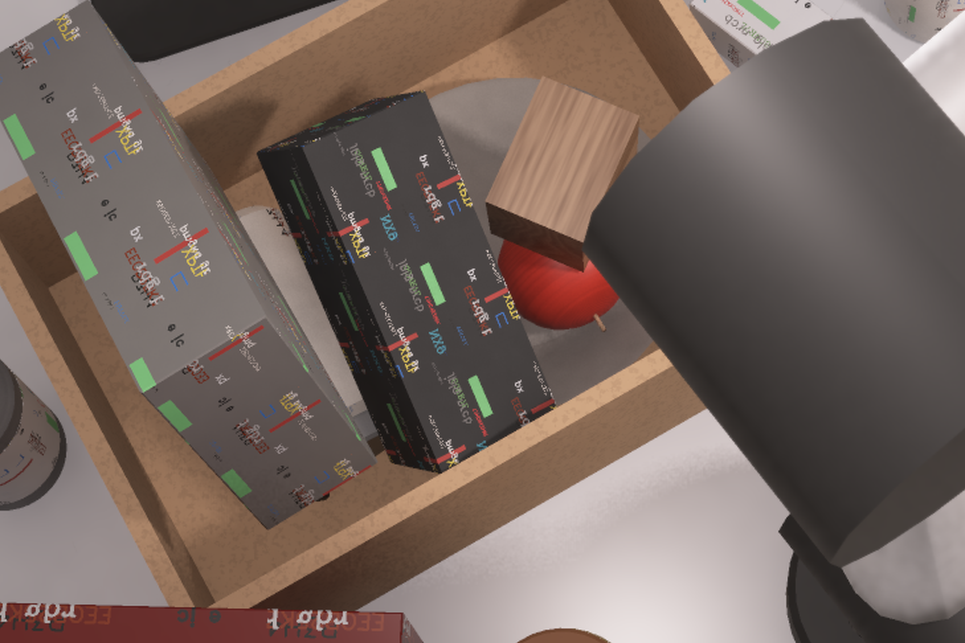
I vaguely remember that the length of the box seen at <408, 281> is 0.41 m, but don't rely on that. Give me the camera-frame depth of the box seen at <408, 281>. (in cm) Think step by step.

Physical size ≈ 18.1 cm
Edges: (337, 115), (482, 449)
Size in pixels = √((482 - 337)² + (449 - 115)²) = 364 px
Focal length ≈ 2430 px
Depth = focal length · physical size / size in pixels = 2430 · 18.1 / 364 = 120.8 cm
